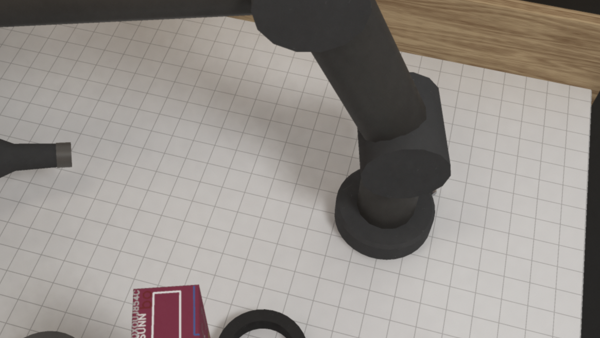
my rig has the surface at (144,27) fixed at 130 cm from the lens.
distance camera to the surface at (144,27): 130 cm.
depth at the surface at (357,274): 103.7 cm.
